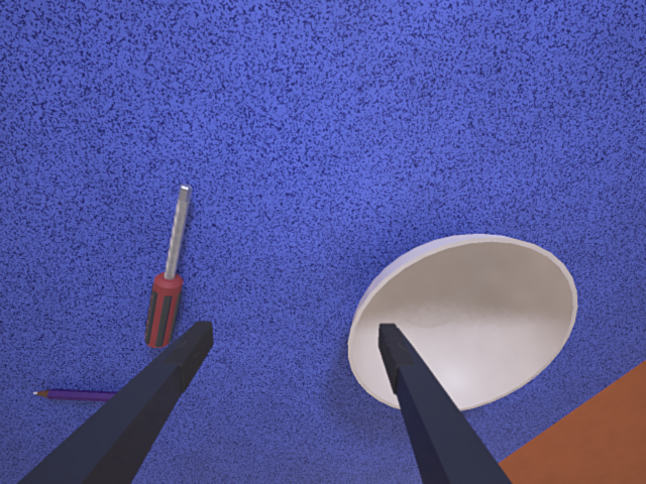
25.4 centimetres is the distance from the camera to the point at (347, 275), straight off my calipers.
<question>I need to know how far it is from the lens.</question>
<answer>25.4 centimetres</answer>
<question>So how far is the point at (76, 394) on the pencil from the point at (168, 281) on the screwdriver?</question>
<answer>16.5 centimetres</answer>
